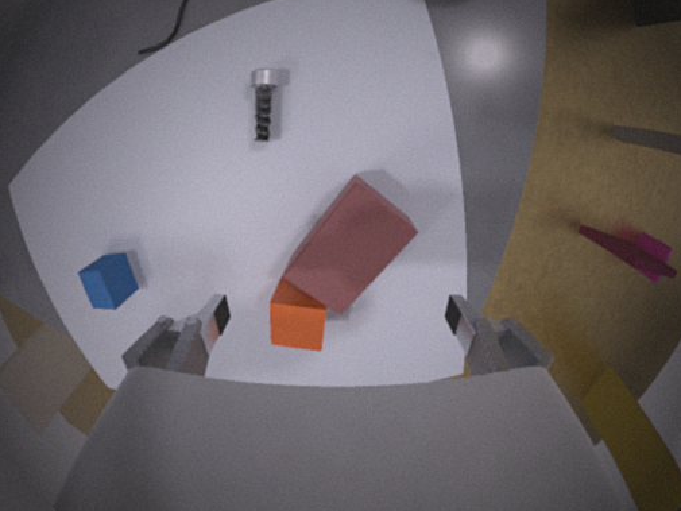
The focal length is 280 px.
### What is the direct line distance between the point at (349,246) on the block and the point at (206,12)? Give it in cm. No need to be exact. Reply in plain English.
~20 cm

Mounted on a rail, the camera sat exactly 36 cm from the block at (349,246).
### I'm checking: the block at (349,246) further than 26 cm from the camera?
yes

